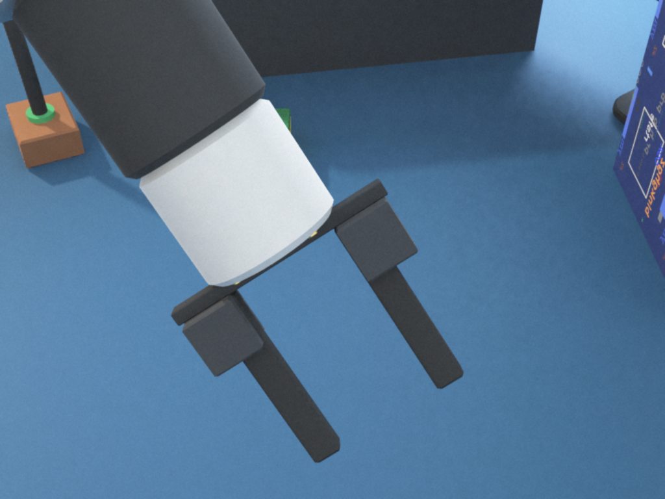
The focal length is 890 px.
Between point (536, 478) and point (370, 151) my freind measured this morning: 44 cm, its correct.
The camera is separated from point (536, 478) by 69.8 cm.
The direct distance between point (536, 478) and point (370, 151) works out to 44 cm.
